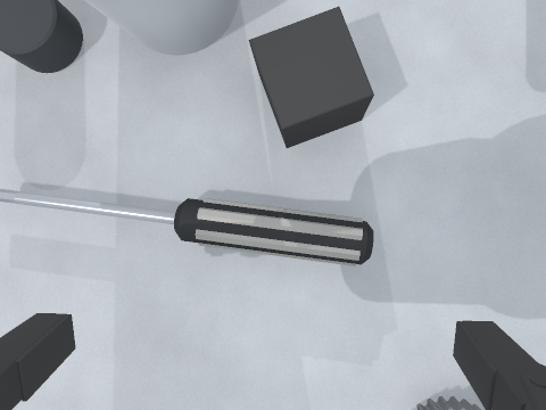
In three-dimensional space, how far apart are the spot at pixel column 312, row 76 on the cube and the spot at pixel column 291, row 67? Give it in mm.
8 millimeters
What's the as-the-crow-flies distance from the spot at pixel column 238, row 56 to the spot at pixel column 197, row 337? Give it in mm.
125 millimeters
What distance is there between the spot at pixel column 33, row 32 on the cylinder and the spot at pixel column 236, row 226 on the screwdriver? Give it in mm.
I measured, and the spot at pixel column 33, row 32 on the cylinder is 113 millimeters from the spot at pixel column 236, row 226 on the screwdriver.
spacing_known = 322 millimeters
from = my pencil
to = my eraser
113 millimeters
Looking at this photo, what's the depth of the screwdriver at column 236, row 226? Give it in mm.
166 millimeters
